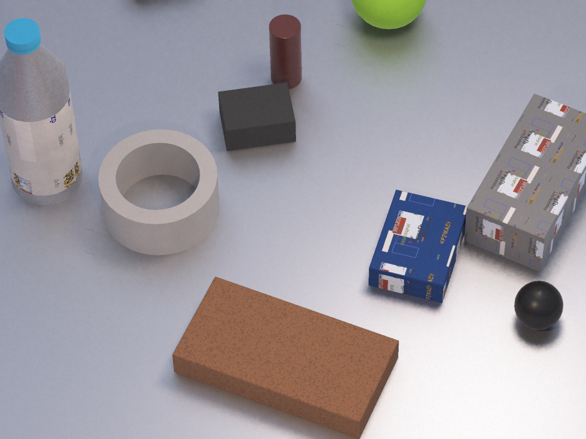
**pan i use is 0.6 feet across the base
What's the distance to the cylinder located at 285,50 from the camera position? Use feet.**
6.8 feet

